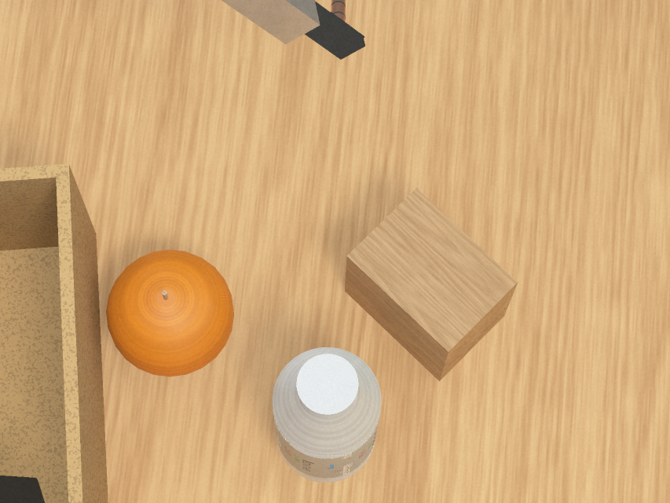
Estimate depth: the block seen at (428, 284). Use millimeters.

955 millimeters.

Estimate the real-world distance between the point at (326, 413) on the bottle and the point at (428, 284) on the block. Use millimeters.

111 millimeters.

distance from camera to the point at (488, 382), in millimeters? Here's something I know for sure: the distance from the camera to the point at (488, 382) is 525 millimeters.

525 millimeters.

